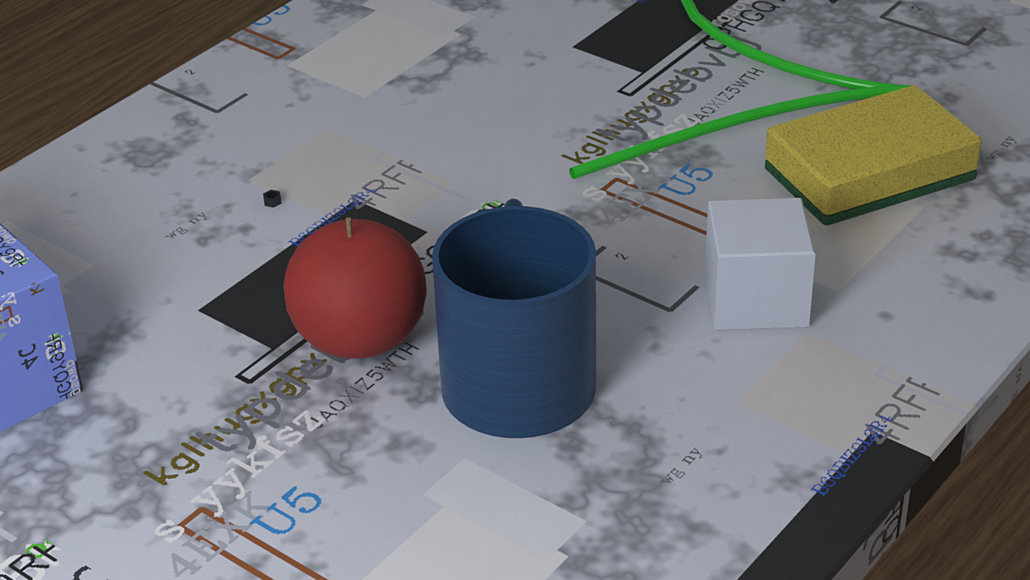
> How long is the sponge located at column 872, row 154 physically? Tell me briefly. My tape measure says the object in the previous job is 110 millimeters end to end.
Around 108 millimeters, longest side.
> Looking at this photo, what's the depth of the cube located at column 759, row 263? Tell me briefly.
About 928 millimeters from the camera.
